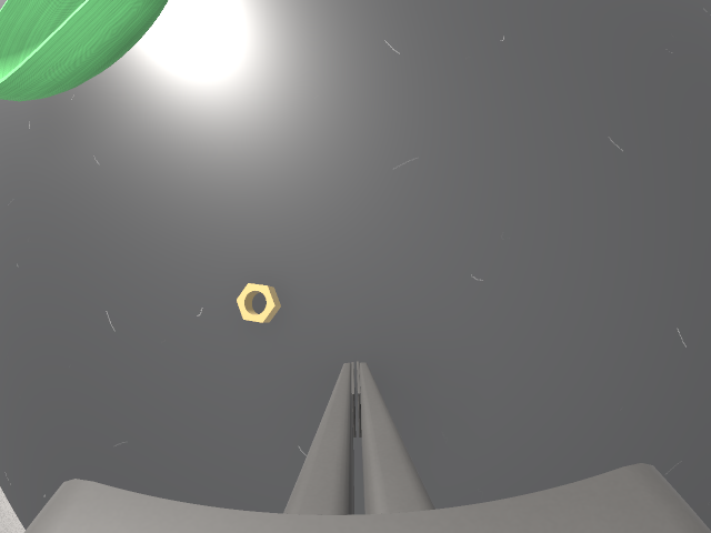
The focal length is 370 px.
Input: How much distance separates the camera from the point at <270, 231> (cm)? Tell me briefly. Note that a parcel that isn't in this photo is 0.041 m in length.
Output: 13.3 centimeters or so.
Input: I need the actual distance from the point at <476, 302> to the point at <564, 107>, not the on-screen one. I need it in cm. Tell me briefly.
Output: My estimate is 9 centimeters.
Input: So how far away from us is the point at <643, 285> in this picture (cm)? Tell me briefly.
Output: Close to 11.2 centimeters.
